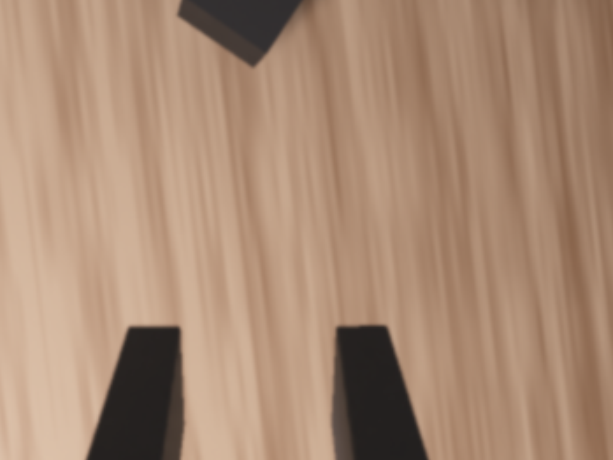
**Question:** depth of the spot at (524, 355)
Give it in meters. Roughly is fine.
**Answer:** 0.28 m

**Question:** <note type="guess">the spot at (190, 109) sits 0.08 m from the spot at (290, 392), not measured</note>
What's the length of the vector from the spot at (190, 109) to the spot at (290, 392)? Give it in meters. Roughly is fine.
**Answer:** 0.09 m

